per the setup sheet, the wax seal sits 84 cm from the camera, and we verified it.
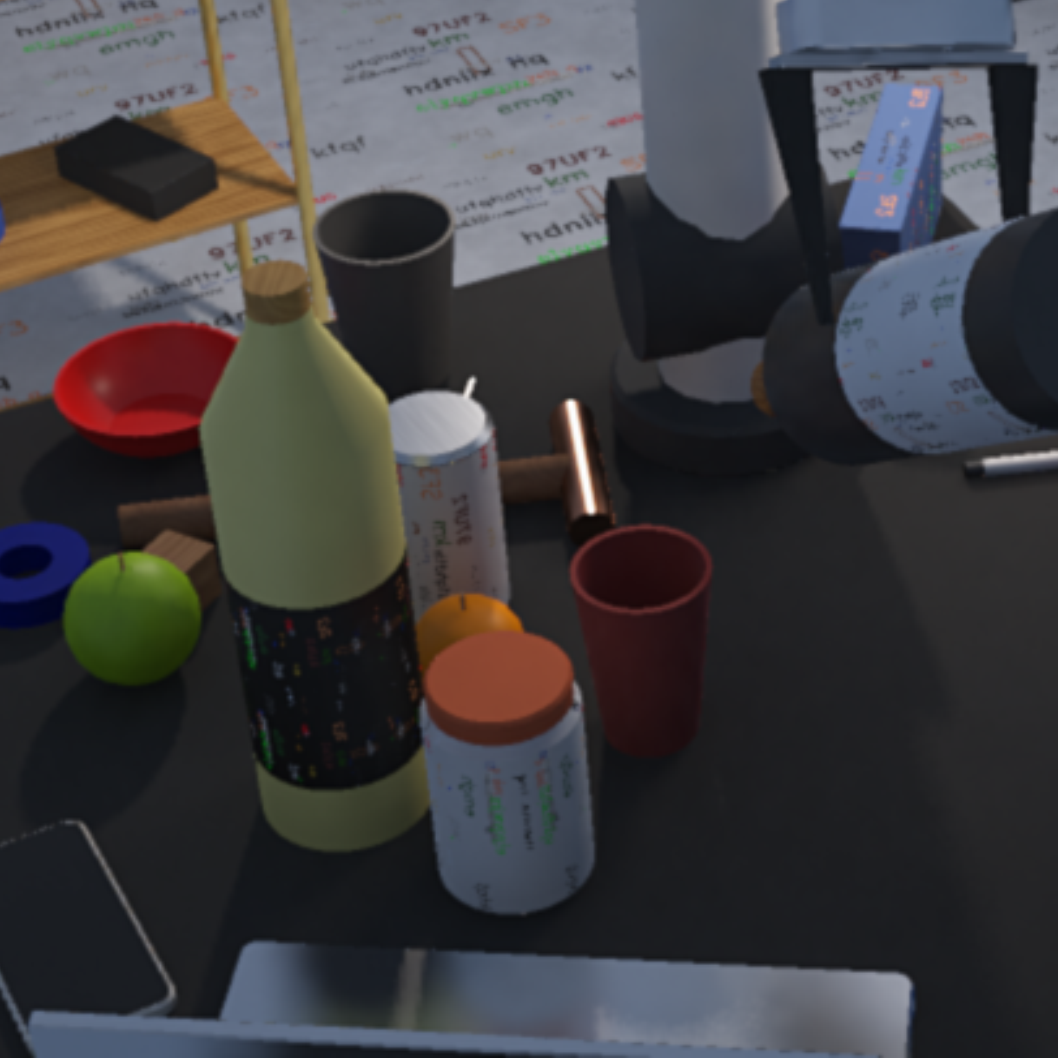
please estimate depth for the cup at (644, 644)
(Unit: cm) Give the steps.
Real size ~ 6.0 cm
Edge pixels: (585, 642), (704, 642)
Size in pixels = 704 - 585 = 119 px
Focal length ~ 3030 px
Distance = focal length * real size / size in pixels = 3030 * 6.0 / 119 = 152.8 cm
